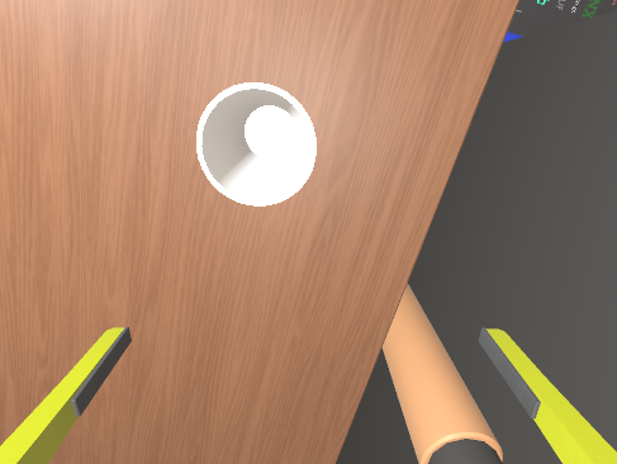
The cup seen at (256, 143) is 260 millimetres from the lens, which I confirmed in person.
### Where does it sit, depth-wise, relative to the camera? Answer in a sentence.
The distance between the lens and the cup seen at (256, 143) is 260 millimetres.

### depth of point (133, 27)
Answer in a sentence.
The camera sees point (133, 27) at a depth of 238 millimetres.

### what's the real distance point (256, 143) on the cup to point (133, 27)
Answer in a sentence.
The vector from point (256, 143) on the cup to point (133, 27) has a length of 105 millimetres.

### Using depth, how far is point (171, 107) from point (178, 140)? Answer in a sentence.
The segment joining point (171, 107) and point (178, 140) has a length of 22 millimetres.

